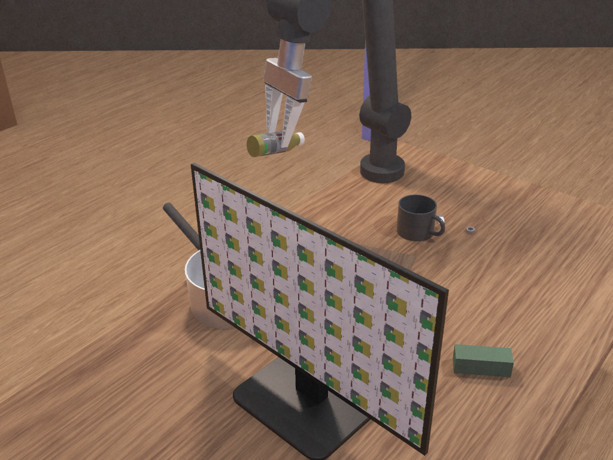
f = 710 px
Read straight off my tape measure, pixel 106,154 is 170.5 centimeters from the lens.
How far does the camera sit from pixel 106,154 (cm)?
The answer is 170.5 centimeters.

